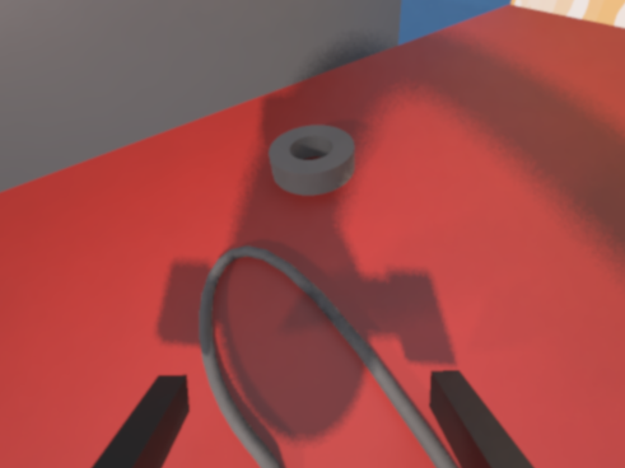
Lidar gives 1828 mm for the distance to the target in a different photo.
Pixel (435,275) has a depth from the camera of 200 mm.
